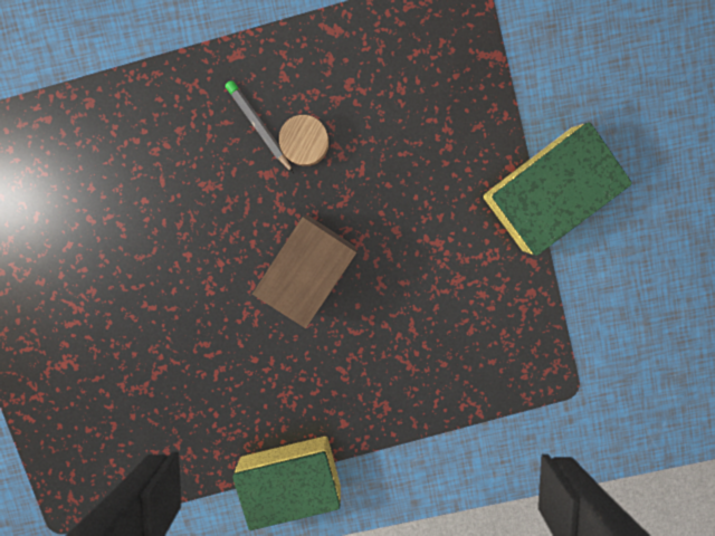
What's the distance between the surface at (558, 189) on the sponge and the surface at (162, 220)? 13in
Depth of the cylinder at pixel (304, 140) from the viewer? 17in
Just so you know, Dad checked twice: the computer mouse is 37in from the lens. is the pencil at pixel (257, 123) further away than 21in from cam no
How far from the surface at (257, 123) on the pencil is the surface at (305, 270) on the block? 5in
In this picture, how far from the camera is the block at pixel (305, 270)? 16in
